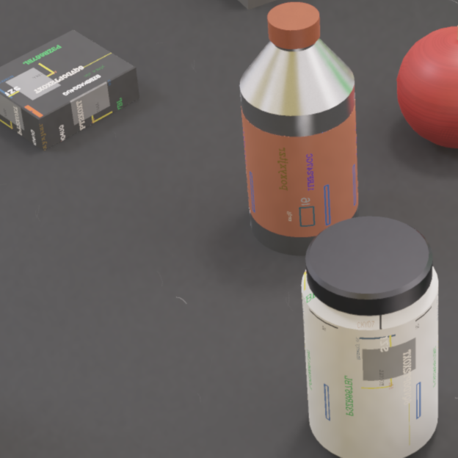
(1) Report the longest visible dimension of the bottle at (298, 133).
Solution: Around 16 centimetres
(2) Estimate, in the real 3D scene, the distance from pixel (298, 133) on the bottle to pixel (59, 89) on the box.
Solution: Around 23.1 centimetres
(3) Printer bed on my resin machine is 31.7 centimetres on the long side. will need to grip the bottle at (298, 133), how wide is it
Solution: Around 6.7 centimetres
